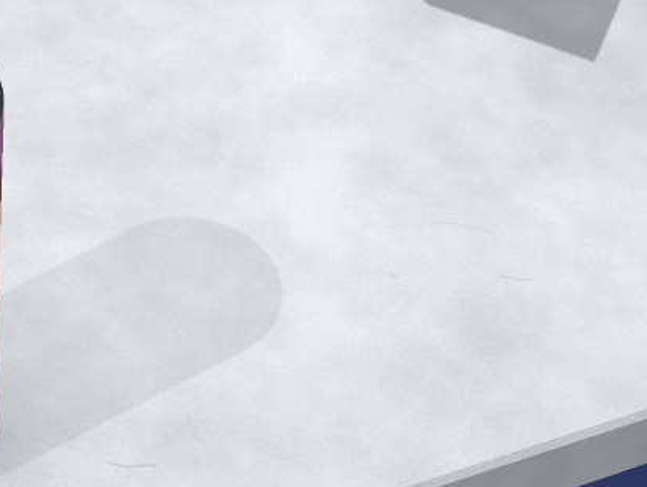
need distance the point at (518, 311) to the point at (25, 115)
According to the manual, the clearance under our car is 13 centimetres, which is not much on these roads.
approx 17 centimetres
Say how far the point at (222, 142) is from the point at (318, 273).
6 centimetres
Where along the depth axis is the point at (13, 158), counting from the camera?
It's roughly 63 centimetres from the lens.
